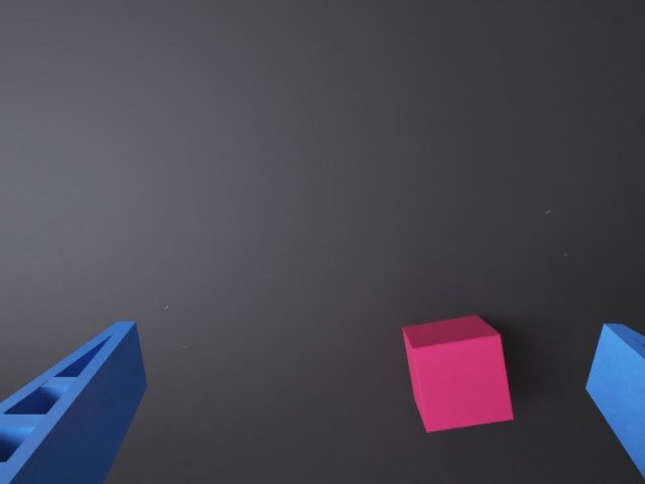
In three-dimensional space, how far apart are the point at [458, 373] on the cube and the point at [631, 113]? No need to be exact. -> Approximately 6 inches
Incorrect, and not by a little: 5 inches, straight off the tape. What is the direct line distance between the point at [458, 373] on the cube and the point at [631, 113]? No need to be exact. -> 5 inches
